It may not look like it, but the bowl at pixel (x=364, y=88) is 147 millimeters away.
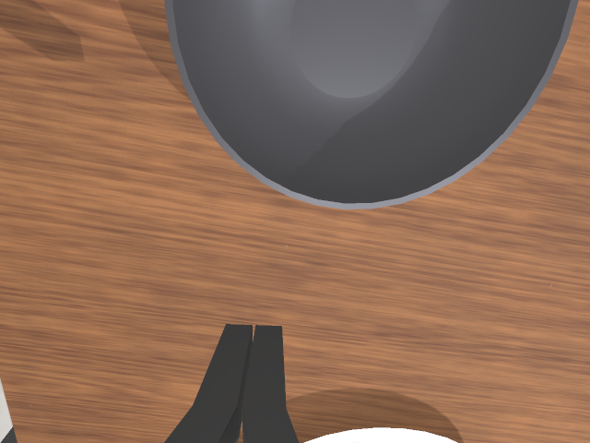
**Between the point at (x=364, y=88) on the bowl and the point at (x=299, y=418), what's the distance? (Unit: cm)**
22.4

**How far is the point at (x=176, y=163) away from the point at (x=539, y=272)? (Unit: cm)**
20.7

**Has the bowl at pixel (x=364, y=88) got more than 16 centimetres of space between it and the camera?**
Nope.

